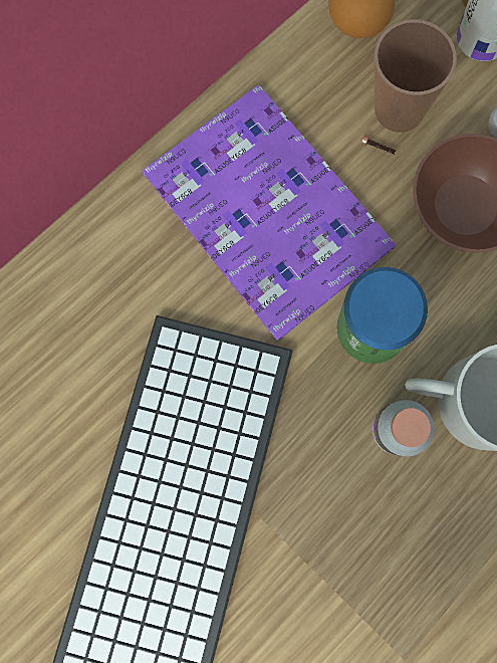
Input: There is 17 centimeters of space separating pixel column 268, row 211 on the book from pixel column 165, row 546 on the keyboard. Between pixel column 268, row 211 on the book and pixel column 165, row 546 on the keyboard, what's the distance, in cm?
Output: Using the given value, 17 centimeters.
